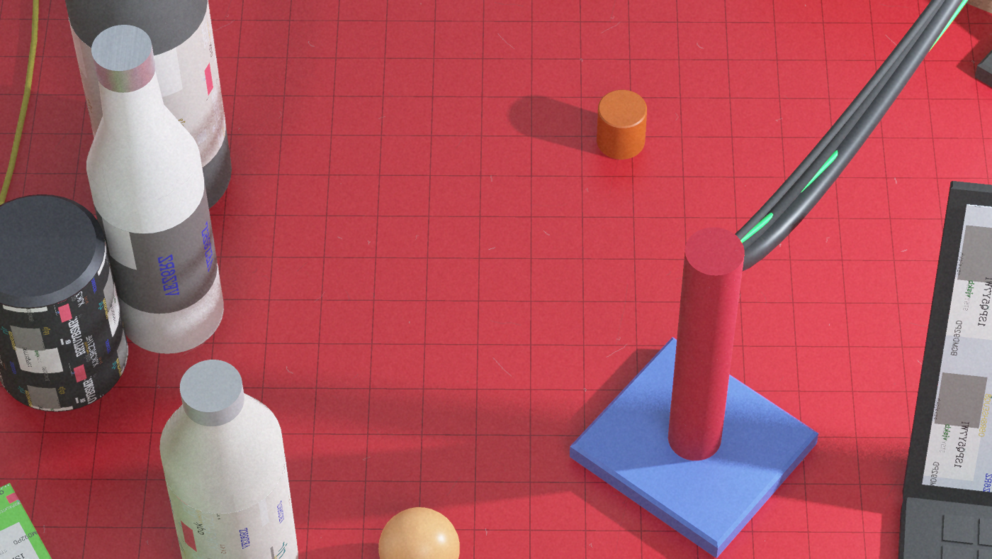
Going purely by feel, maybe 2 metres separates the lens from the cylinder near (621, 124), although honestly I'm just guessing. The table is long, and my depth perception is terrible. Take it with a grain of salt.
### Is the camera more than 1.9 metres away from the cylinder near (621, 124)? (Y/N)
N.

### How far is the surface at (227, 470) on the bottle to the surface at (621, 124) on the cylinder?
~0.4 metres.

